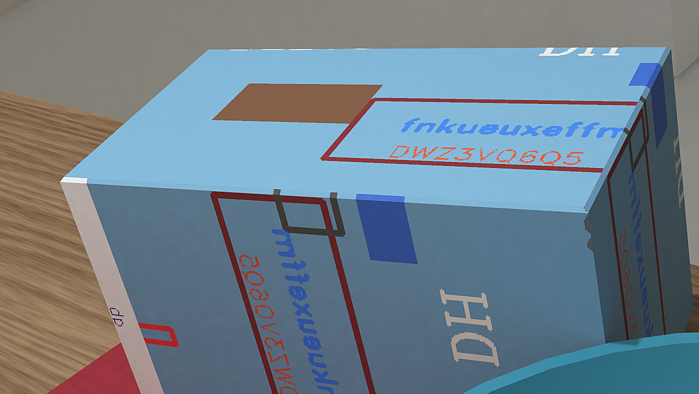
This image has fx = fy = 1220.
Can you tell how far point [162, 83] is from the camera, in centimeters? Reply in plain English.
It's about 270.4 cm away.
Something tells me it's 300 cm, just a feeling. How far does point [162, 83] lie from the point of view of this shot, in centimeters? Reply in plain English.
Roughly 270.4 cm.
